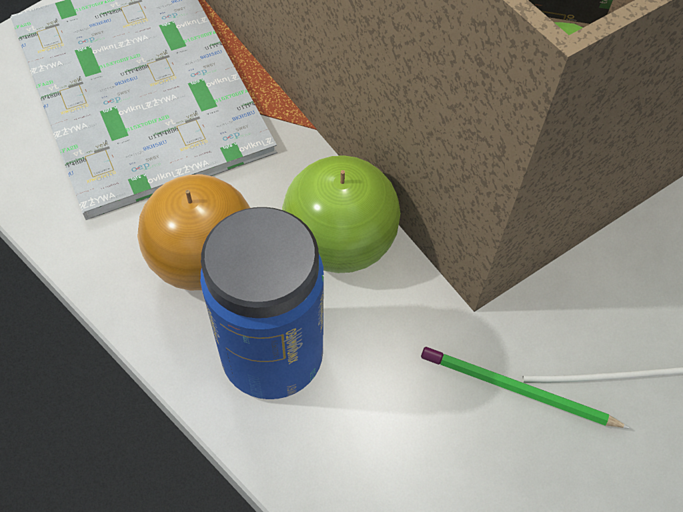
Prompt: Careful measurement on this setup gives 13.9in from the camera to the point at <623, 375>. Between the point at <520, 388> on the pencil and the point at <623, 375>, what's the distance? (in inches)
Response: It comes to 1.9in.

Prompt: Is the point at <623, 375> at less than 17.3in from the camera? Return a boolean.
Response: True

